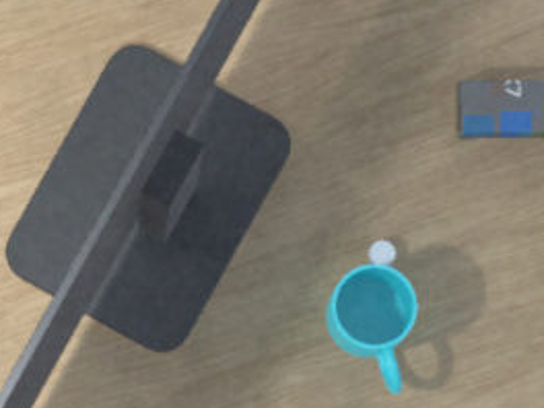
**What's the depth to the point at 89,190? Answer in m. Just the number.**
3.45

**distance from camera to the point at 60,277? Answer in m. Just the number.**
3.44

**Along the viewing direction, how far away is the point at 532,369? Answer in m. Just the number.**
3.46

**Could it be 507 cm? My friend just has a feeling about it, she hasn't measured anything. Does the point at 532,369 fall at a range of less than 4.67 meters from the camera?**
yes

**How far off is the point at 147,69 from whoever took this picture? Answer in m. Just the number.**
3.46

